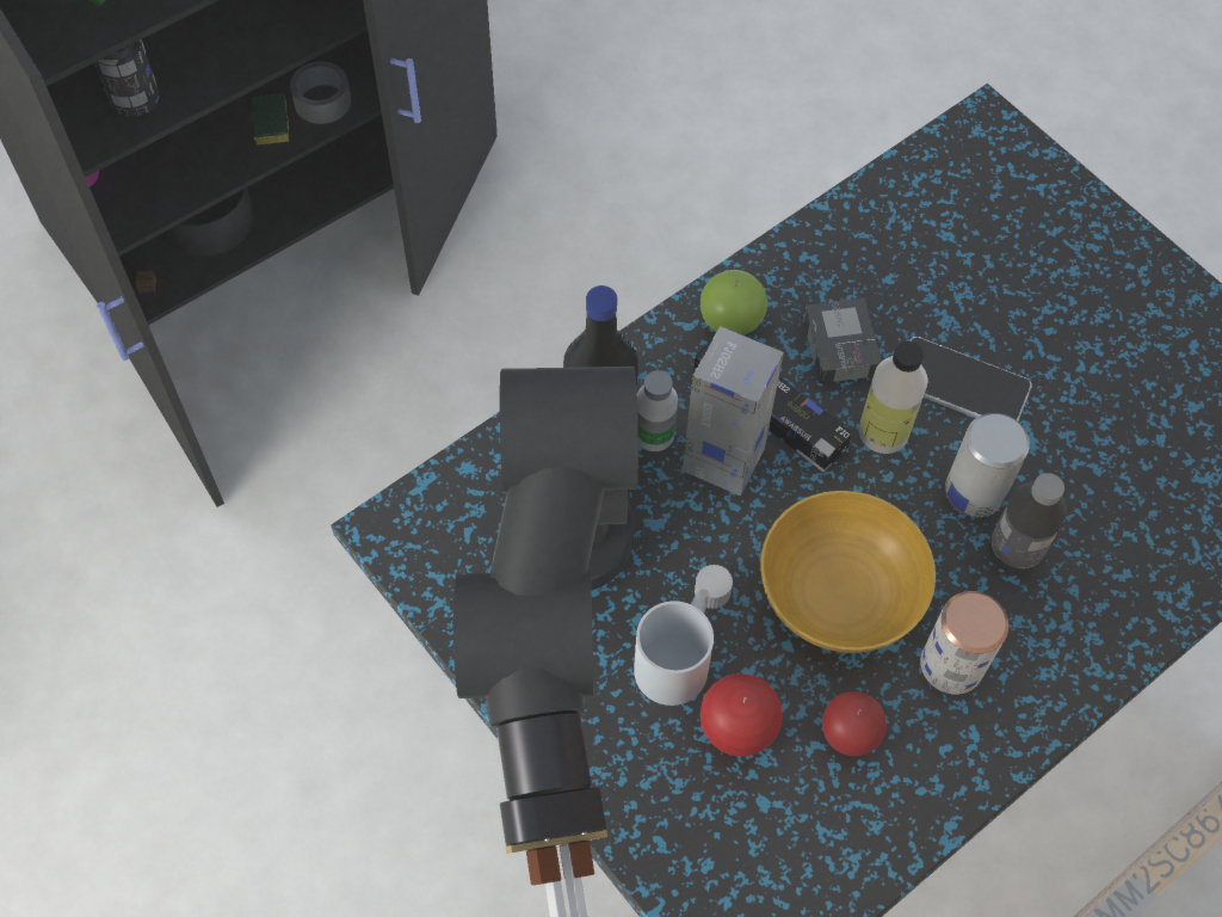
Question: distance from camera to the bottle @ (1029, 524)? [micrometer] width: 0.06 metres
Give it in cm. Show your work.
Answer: Actual size = 6.0 cm (given)
Endpoints: (1005, 509), (1054, 536)
Apparent size = √((1054 − 1005)² + (536 − 509)²) = 56 px
Focal length ≈ 1650 px
Depth = focal length × actual size ÷ apparent size = 1650 × 6.0 ÷ 56 = 176.8 cm
